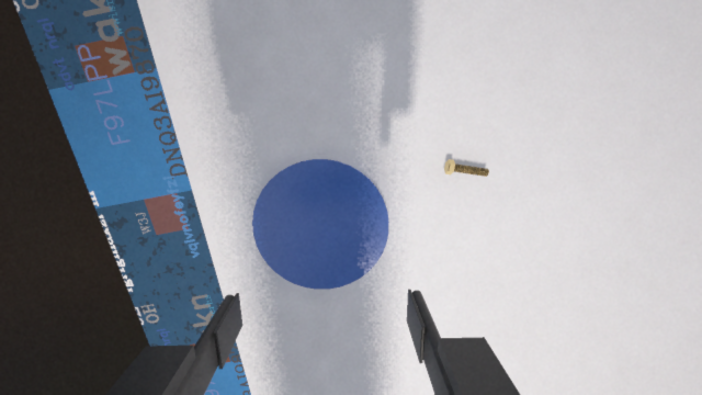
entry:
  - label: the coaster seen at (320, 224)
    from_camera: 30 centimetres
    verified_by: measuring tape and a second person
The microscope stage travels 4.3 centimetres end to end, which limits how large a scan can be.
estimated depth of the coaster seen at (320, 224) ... 30 centimetres
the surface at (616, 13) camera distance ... 26.6 centimetres
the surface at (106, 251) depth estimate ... 68 centimetres
